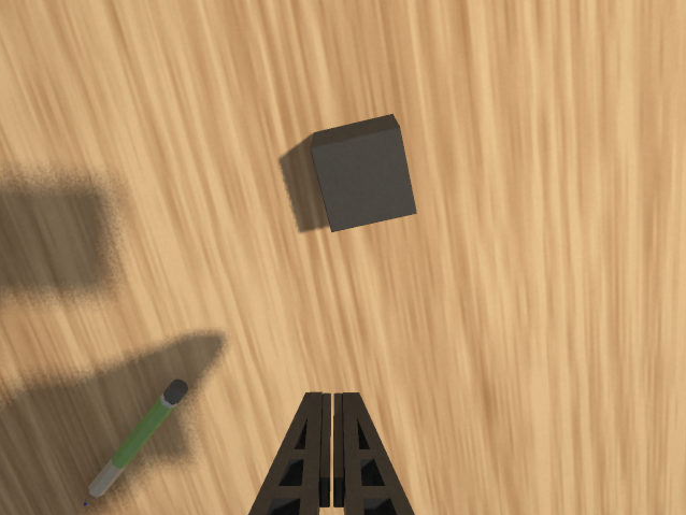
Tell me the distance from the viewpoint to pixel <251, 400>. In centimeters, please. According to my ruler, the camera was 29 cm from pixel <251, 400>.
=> 29cm
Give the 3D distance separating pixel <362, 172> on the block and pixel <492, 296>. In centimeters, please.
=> 9.6cm
